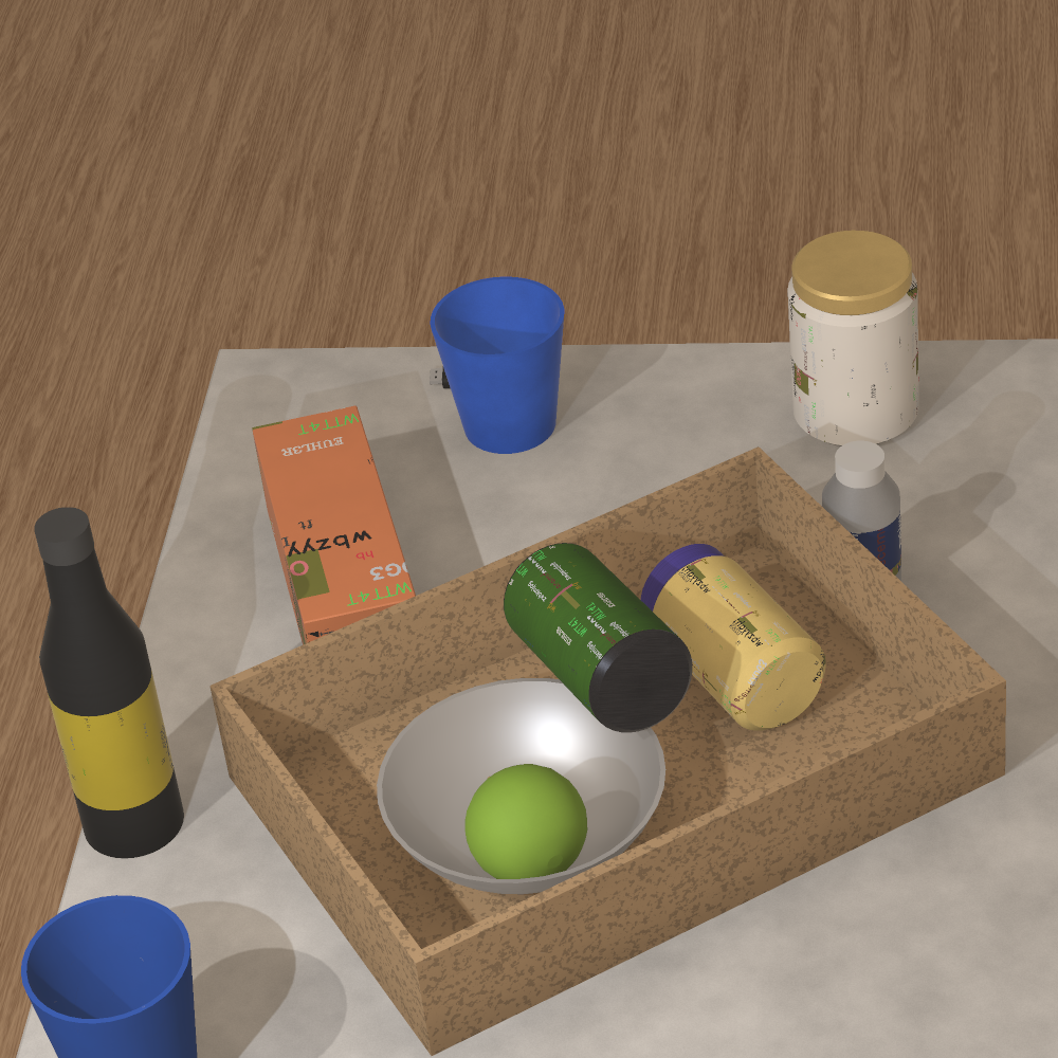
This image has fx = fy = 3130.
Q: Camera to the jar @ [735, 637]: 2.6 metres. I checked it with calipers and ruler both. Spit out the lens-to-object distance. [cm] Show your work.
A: Depth ~ 260.0 cm, as given
There's nothing to calculate: the depth is 260.0 cm.
